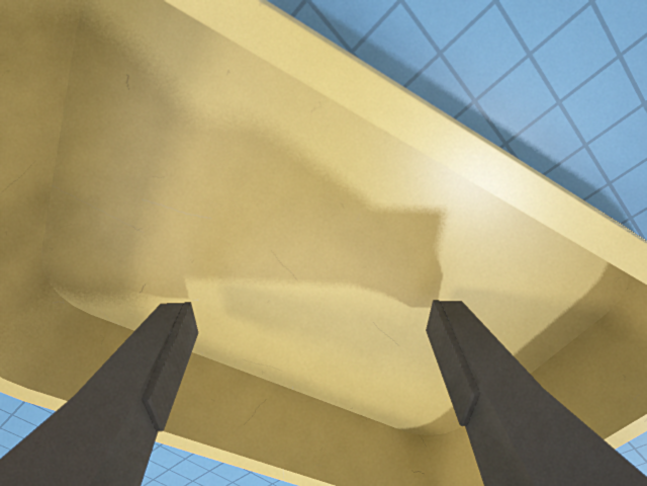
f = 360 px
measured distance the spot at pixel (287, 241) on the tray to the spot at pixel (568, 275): 89 millimetres
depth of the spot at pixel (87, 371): 111 millimetres
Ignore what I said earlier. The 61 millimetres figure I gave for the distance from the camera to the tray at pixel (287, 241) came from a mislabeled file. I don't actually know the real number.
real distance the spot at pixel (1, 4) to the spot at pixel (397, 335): 128 millimetres
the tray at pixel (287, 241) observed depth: 109 millimetres
